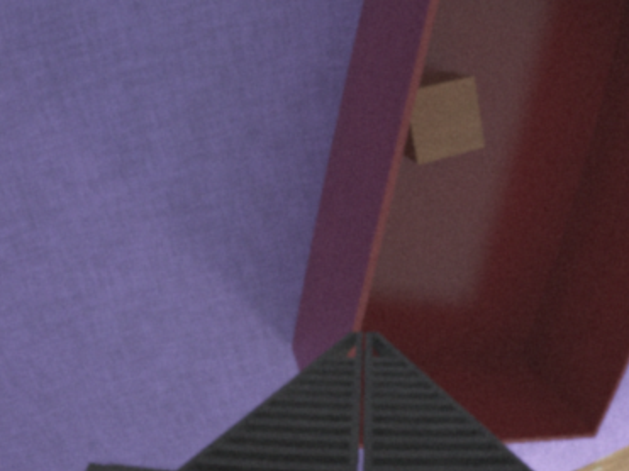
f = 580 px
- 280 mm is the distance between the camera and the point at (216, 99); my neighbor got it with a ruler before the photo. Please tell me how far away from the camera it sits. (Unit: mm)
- 280 mm
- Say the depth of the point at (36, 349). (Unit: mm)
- 304 mm
